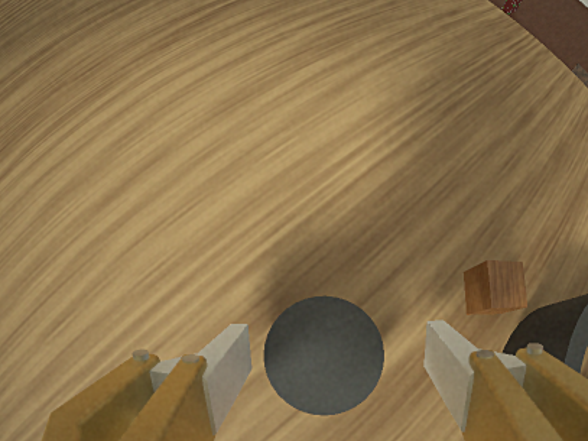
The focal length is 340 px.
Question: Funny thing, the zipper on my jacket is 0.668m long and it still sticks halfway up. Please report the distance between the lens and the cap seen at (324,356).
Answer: 0.11m or so.

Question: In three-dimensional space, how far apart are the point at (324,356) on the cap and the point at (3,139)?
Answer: They're about 0.249m apart.

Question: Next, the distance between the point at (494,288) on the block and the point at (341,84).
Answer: I get 0.146m.

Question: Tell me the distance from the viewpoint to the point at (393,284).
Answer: I'd estimate 0.151m.

